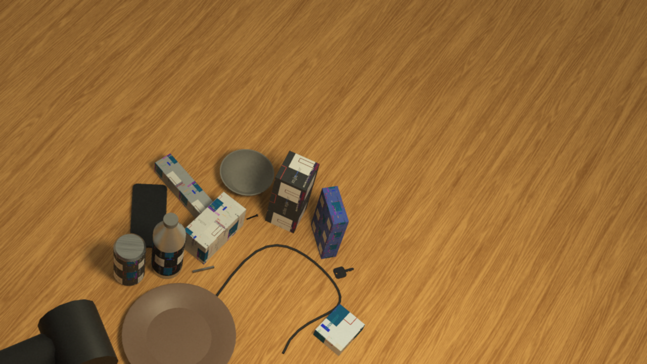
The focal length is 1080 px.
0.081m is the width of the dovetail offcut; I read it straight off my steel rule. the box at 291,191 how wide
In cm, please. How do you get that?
Distance from the camera ≈ 233.3 cm
Edges: (272, 186), (309, 197)
Size in the image = √((309 − 272)² + (197 − 186)²) = 39 px
True size = distance from the camera × size in the image ÷ focal length = 233.3 × 39 ÷ 1080 = 8.4 cm
